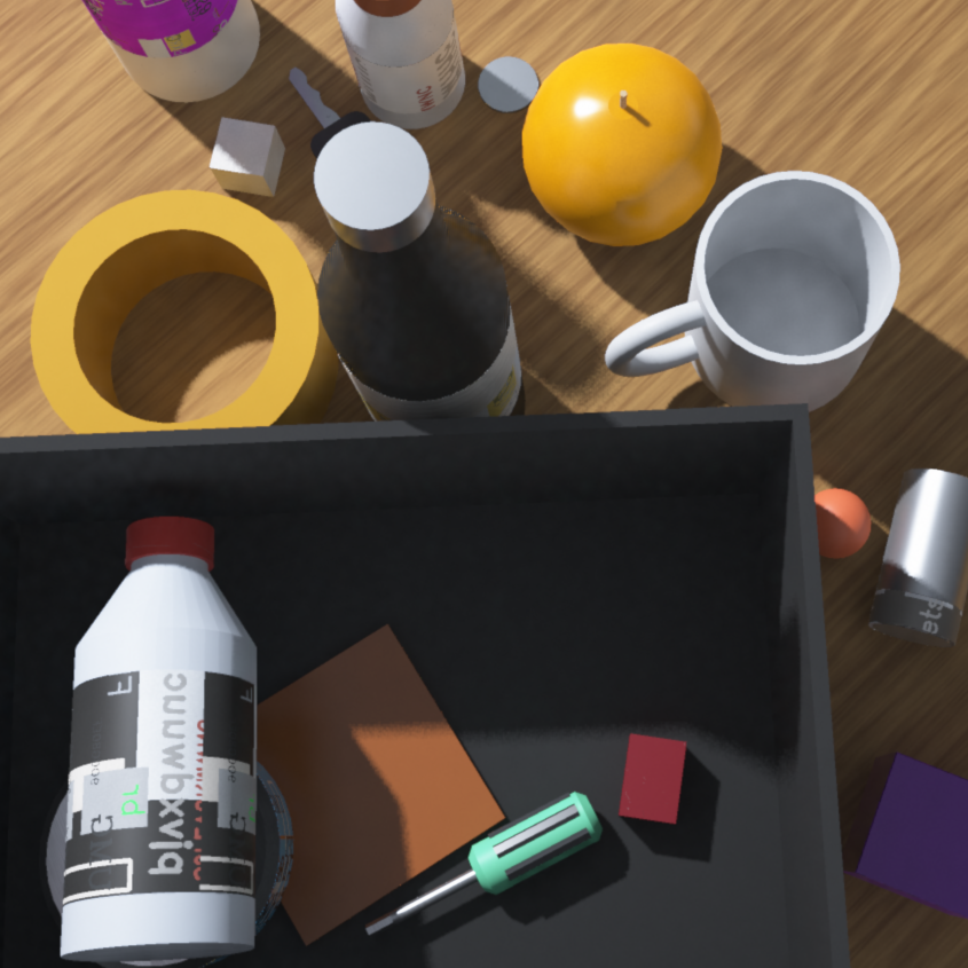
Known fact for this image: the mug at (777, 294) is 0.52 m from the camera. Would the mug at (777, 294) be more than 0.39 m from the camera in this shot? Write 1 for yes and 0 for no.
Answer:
1
